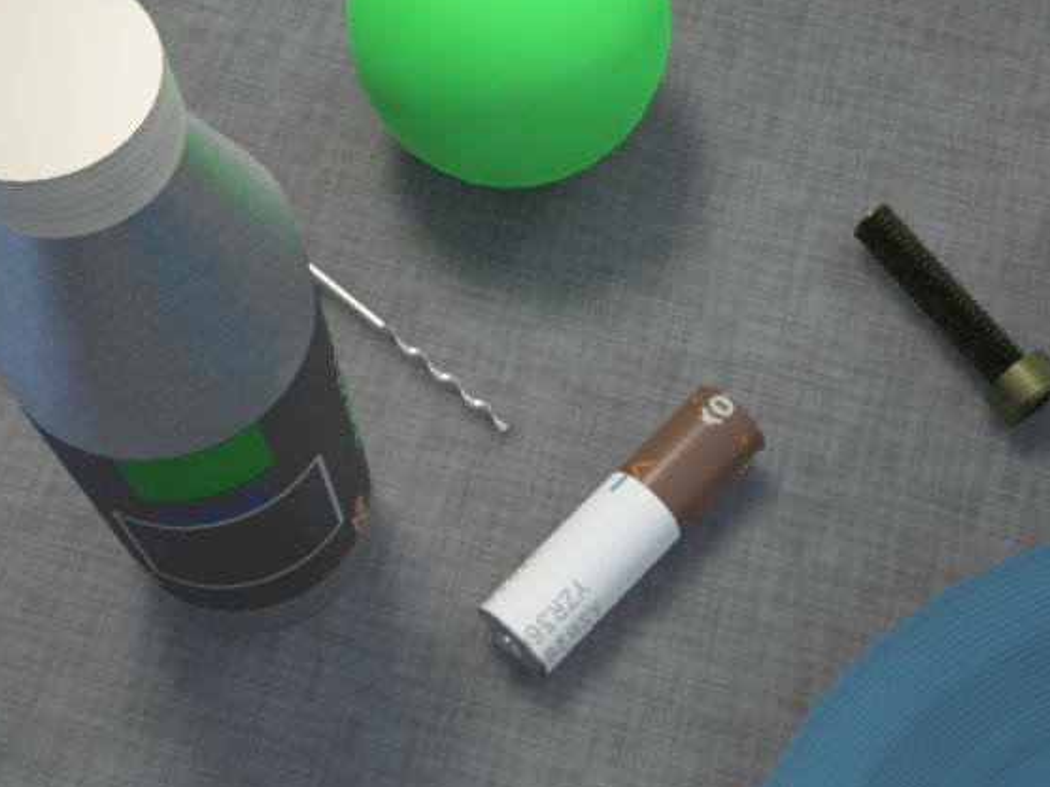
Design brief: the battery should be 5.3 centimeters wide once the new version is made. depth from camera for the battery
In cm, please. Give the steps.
Actual size ≈ 1.8 cm
Opposite edges: (591, 495), (655, 559)
Size in pixels = √((655 - 591)² + (559 - 495)²) = 91 px
Focal length ≈ 1640 px
Distance from the camera = focal length × actual size / size in pixels = 1640 × 1.8 / 91 = 32.4 cm
